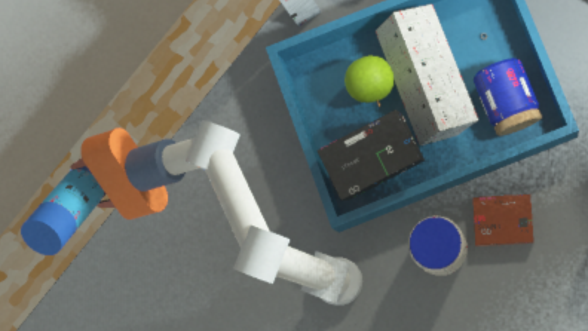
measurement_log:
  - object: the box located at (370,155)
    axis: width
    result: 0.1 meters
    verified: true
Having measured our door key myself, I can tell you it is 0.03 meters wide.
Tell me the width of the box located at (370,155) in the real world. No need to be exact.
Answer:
Using the given value, 0.1 meters.
